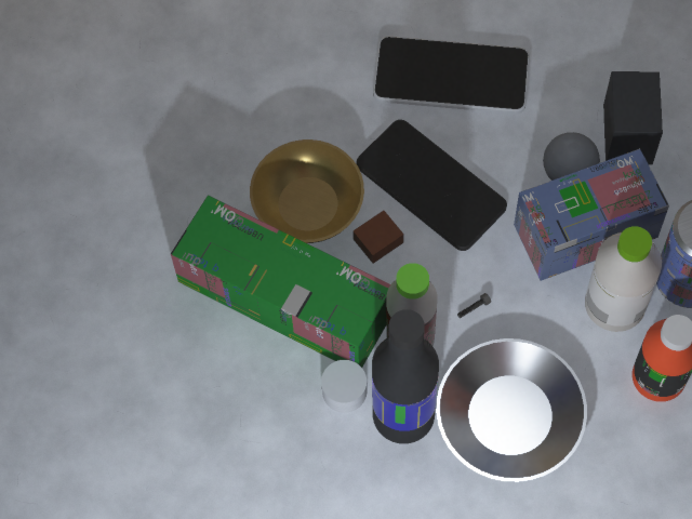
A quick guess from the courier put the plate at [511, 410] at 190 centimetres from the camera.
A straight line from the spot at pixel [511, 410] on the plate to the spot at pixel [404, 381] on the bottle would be 19 centimetres long.
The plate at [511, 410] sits 164 centimetres from the camera.
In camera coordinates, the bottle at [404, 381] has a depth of 149 centimetres.
